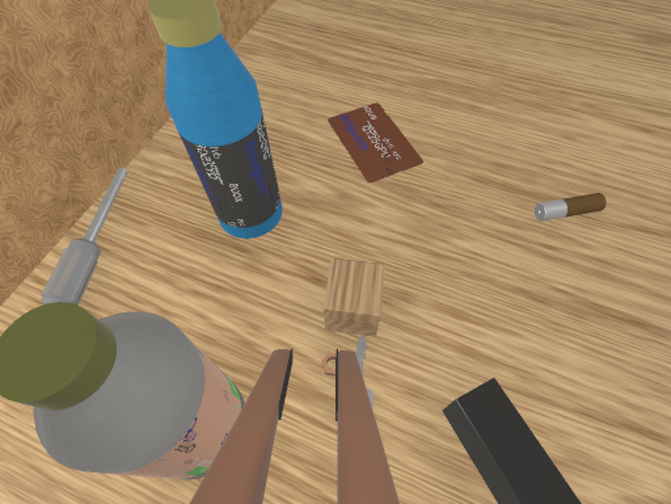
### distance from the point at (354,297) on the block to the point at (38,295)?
about 22.9 cm

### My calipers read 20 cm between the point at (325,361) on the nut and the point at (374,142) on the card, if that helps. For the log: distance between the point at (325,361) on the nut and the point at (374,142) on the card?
20 cm

